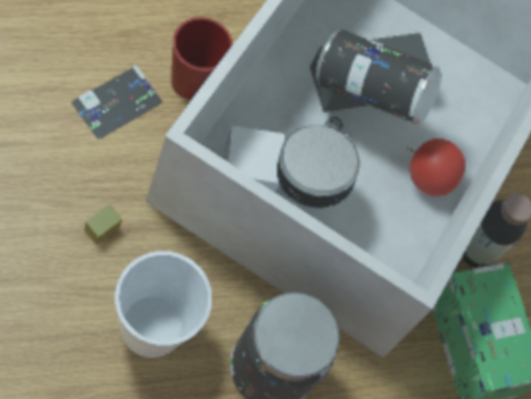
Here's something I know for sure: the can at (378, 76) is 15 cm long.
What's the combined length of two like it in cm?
That would be 30 cm.
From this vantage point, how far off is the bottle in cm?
The scene depth at the bottle is 162 cm.
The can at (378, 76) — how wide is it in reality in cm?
The can at (378, 76) measures 8 cm across.
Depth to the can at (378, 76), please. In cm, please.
The depth of the can at (378, 76) is 163 cm.
